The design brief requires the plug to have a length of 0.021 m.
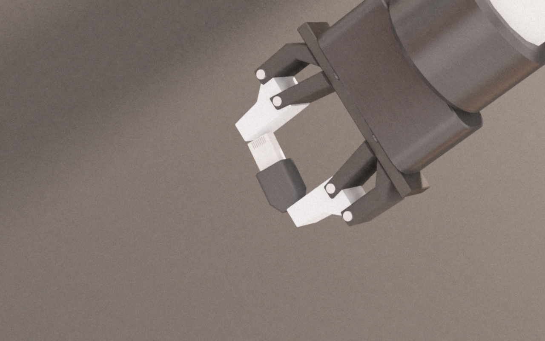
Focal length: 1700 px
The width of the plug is 0.019 m.
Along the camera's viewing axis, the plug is 0.8 m out.
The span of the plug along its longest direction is 0.036 m.
